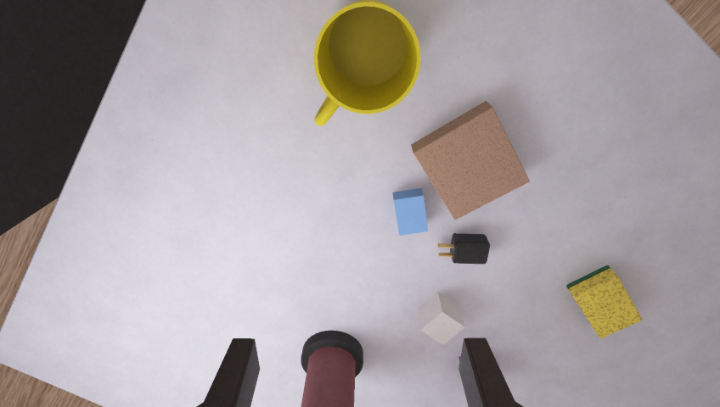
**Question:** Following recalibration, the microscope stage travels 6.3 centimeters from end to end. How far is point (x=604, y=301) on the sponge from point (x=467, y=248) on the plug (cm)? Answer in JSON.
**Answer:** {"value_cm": 19.8}

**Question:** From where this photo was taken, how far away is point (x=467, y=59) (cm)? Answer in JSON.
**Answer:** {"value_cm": 41.9}

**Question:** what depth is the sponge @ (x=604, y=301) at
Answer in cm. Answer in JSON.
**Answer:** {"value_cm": 52.3}

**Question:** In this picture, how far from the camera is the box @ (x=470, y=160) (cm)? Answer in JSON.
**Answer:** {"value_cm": 43.8}

